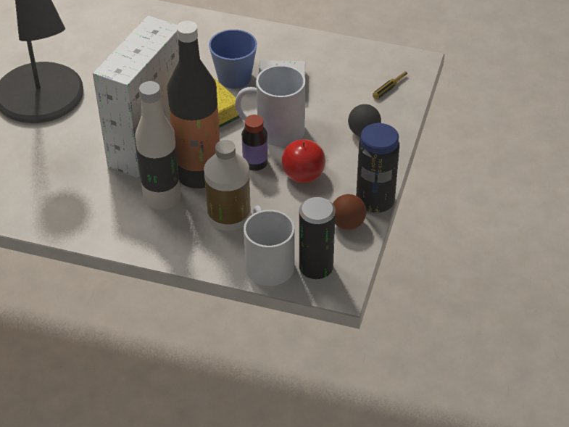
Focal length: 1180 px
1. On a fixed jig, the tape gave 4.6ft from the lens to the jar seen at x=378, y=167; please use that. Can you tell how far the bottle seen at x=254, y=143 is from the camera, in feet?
About 4.9ft
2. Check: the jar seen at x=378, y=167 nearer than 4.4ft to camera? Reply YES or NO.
NO
